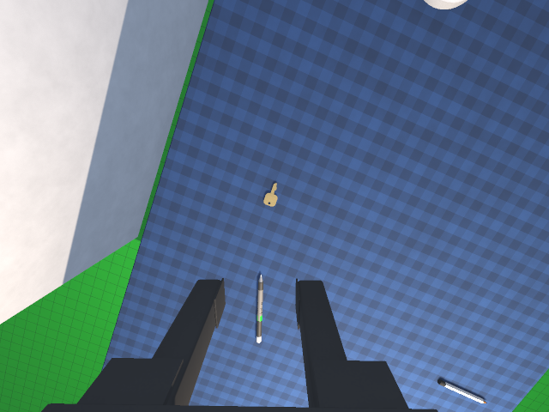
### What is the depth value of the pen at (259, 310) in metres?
~0.443 m

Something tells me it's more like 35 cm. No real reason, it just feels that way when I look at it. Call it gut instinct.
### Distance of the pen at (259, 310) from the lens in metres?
~0.443 m

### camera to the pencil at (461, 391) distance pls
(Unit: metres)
~0.479 m

